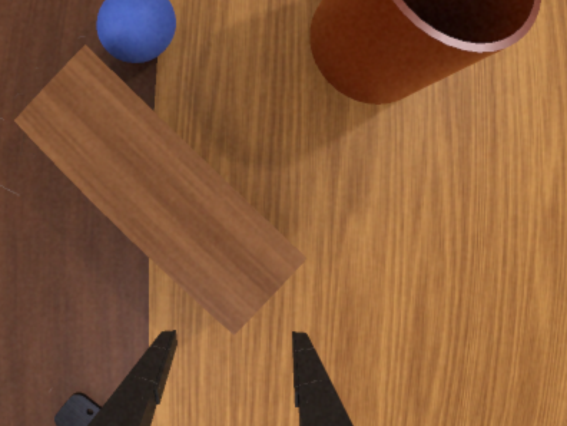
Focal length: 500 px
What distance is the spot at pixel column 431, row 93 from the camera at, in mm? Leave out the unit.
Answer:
264
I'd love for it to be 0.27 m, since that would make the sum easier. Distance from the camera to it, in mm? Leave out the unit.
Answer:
264
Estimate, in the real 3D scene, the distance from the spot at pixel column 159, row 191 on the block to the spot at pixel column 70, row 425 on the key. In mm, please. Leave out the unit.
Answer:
144
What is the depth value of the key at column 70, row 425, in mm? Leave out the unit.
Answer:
239
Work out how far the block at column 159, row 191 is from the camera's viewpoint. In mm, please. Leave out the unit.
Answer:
201
